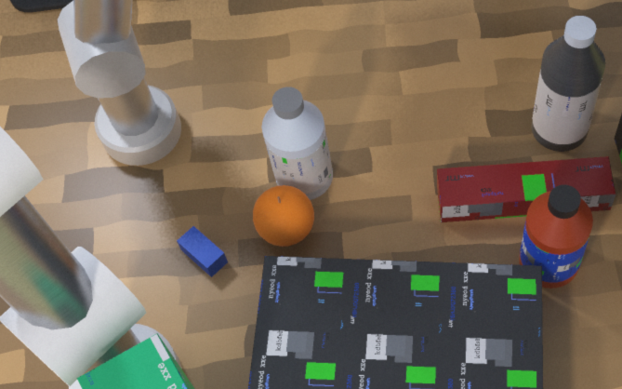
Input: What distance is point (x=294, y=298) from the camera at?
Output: It's 98.7 centimetres away.
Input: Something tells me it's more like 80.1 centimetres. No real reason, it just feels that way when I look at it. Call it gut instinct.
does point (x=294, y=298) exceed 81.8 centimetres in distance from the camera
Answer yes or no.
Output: Yes.
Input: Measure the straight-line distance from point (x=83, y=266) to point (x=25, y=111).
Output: I get 41.5 centimetres.
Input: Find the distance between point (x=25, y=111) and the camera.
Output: Close to 120.4 centimetres.
